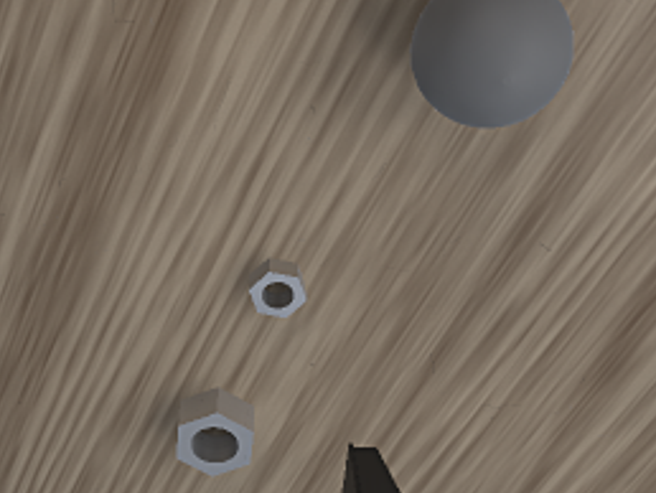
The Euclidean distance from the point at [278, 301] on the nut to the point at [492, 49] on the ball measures 11.4 centimeters.
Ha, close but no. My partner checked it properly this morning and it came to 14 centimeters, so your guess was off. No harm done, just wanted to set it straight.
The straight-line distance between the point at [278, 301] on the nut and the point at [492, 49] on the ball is 14 centimeters.
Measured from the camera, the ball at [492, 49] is 29.9 centimeters away.
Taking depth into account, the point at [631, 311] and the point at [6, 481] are 28.2 centimeters apart.
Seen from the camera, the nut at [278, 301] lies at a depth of 39.3 centimeters.
